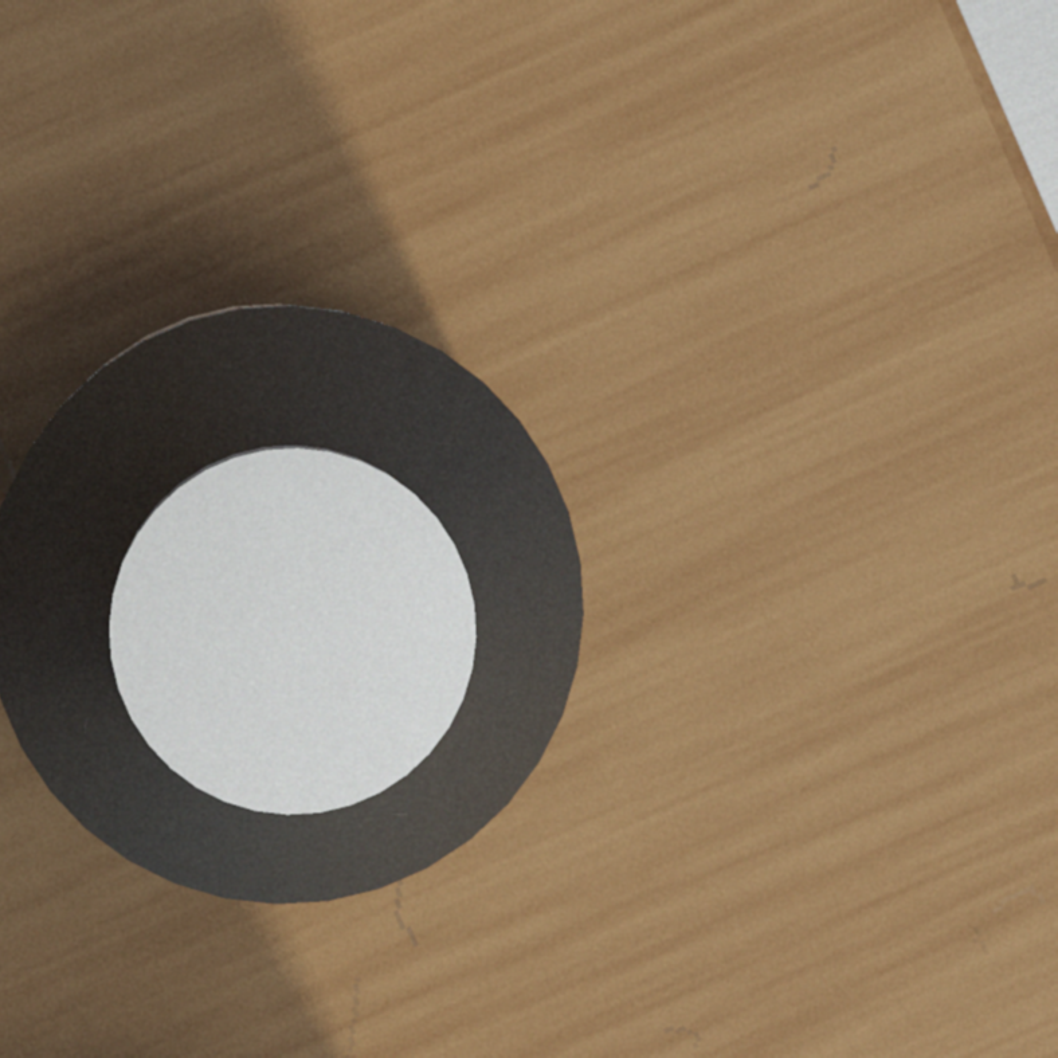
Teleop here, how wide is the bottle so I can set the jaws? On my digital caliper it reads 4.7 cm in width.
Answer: 4.7 cm
